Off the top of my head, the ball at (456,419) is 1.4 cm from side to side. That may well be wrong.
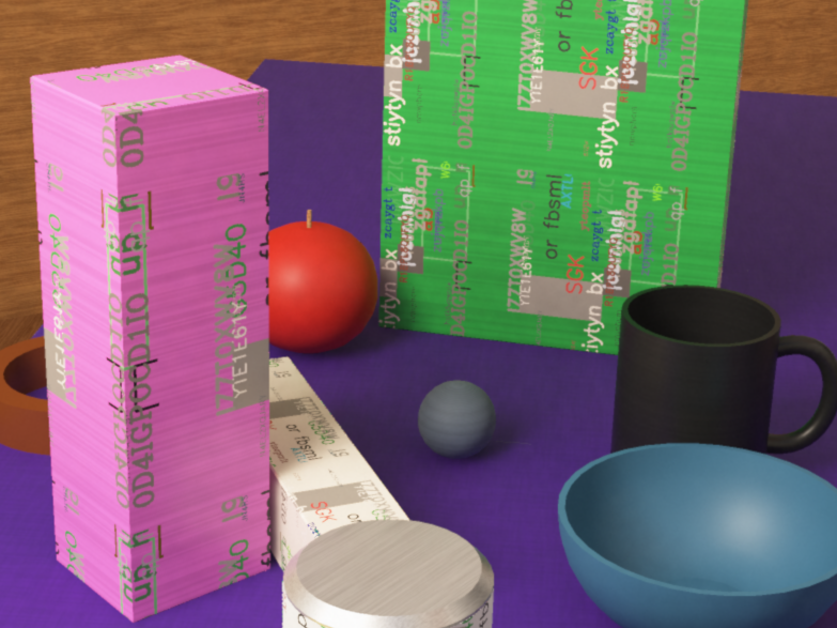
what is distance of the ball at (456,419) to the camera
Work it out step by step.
Actual span: about 3.9 cm
Opposite edges: (418, 419), (495, 419)
Apparent span = 495 - 418 = 77 px
Focal length: about 1670 px
Depth = focal length * actual span / apparent span = 1670 * 3.9 / 77 = 84.6 cm
